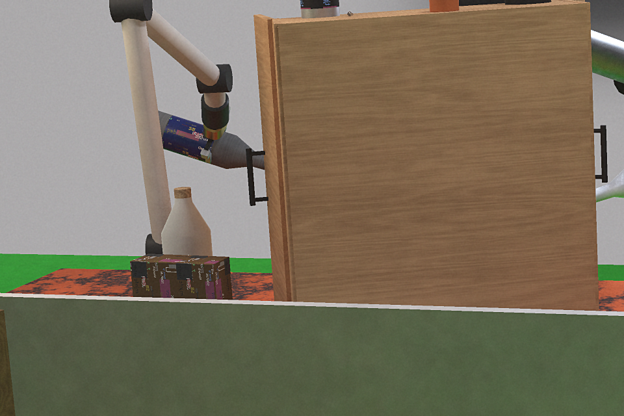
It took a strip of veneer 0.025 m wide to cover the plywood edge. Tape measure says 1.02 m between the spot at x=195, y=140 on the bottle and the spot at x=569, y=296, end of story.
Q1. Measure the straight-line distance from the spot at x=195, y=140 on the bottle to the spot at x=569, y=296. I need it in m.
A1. 1.02 m

